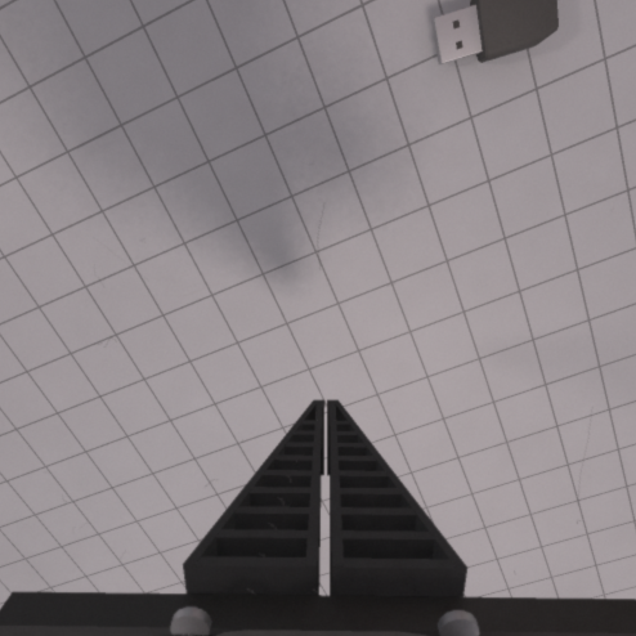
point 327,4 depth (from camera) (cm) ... 14
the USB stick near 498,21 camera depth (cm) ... 14
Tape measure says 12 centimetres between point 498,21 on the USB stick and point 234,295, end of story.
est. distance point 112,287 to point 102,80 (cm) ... 7
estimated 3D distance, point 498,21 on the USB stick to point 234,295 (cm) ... 12
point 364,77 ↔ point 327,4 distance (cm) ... 2
